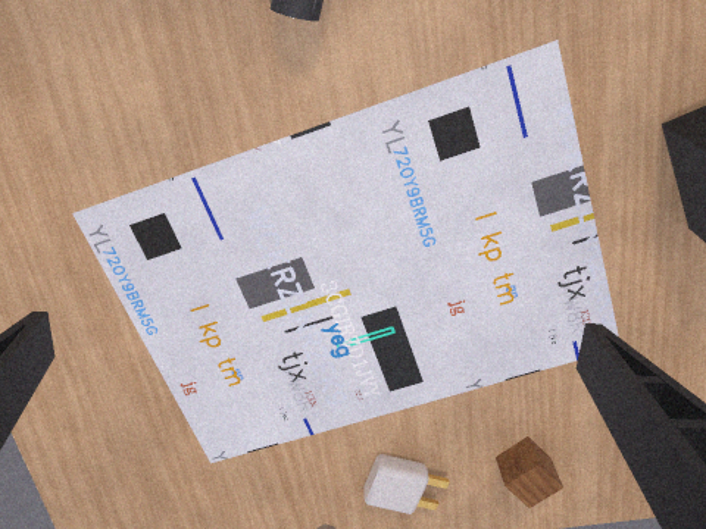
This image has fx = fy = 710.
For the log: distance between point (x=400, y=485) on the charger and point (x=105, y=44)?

Around 34.7 centimeters, point to point.

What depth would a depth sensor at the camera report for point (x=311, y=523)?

Depth: 54.2 centimeters.

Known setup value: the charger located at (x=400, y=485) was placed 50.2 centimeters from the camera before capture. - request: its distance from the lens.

Using the given value, 50.2 centimeters.

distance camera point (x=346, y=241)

The camera is 43.7 centimeters from point (x=346, y=241).

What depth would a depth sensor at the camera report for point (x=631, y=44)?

The depth is 39.3 centimeters.

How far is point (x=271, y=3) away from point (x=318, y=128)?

I get 7.5 centimeters.

